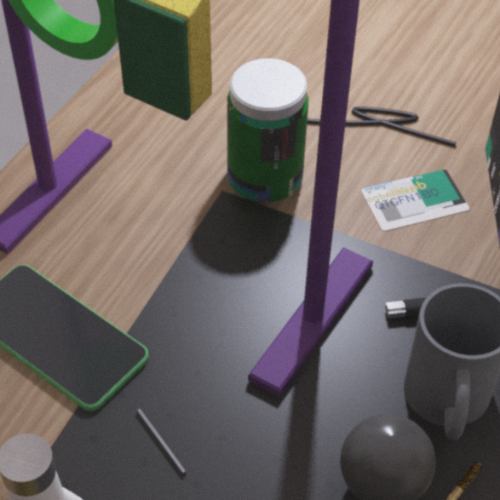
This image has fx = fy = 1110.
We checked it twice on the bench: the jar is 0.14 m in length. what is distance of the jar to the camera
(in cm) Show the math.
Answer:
Actual size = 14.0 cm (your figure)
Edges: (267, 59), (267, 202)
Size in pixels = 202 - 59 = 143 px
Depth = focal length × actual size / size in pixels = 1110 × 14.0 / 143 = 108.7 cm
